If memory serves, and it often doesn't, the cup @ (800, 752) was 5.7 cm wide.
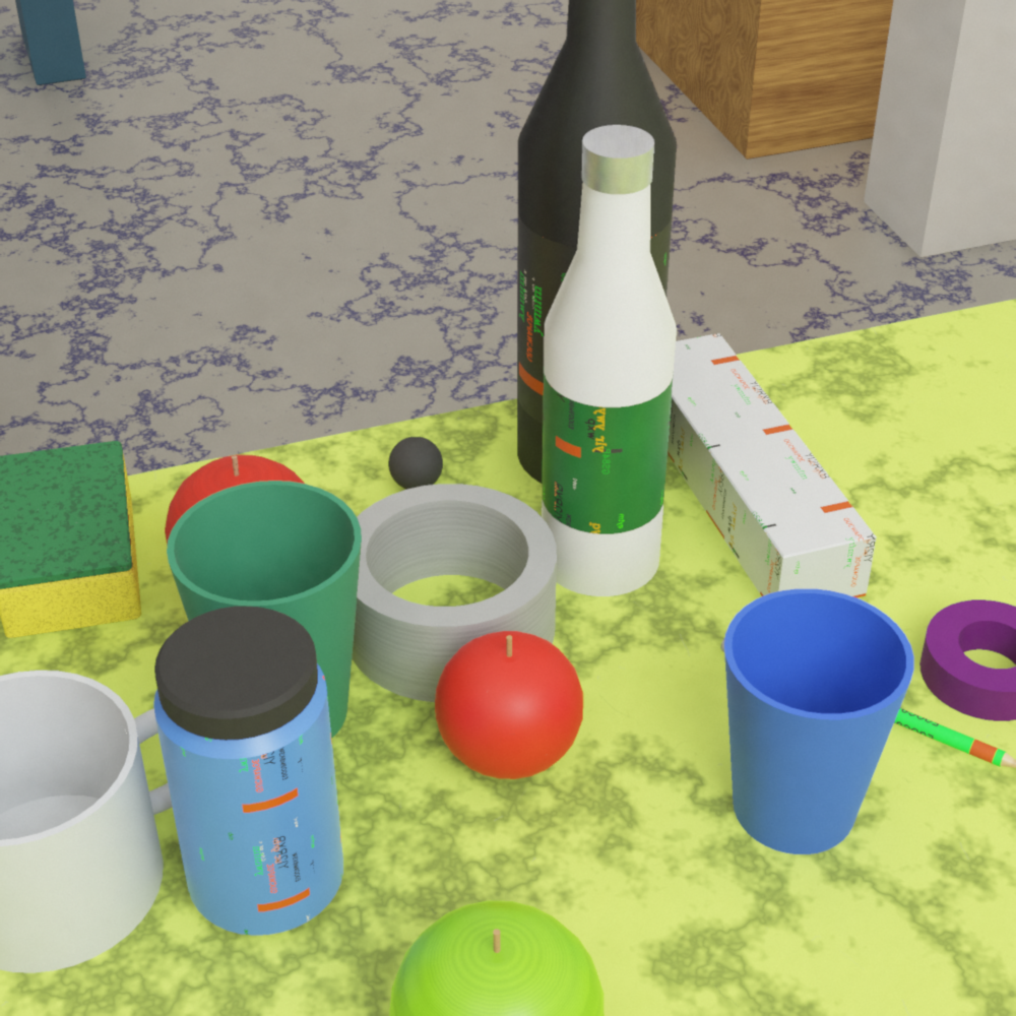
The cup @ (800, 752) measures 6.6 cm across.
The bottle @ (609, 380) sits 75.1 cm from the camera.
